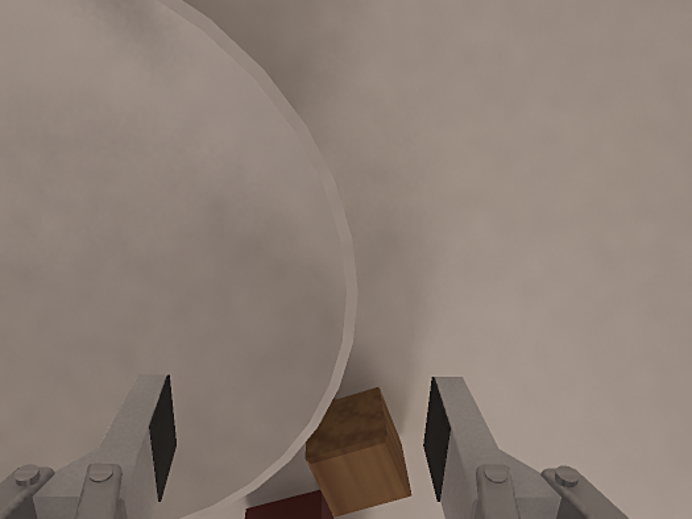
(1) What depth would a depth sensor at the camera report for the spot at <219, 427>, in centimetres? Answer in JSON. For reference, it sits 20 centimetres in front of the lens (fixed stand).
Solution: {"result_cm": 20}
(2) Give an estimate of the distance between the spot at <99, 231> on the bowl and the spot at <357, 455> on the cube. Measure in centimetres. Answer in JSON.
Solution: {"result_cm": 11.1}
